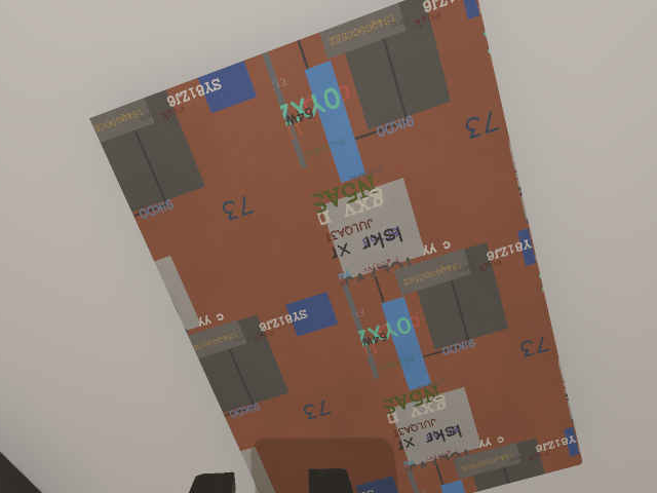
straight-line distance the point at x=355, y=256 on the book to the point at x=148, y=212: 9cm
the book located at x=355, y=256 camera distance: 23cm
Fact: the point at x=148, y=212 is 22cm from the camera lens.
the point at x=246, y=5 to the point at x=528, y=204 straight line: 15cm
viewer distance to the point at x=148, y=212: 22cm
